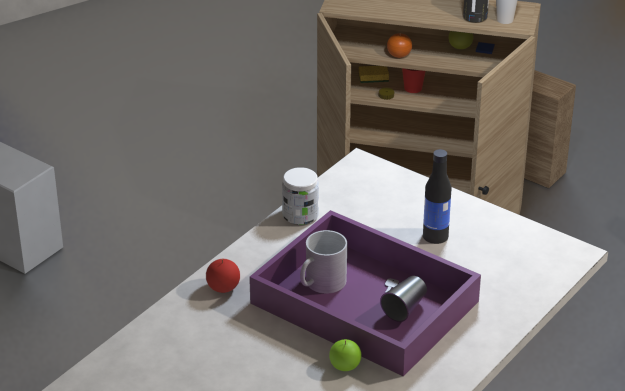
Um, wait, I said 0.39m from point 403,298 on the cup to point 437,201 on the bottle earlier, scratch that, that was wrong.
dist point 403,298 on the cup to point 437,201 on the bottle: 0.3m
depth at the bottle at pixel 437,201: 3.53m
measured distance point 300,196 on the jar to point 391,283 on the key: 0.31m
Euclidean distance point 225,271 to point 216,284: 0.04m
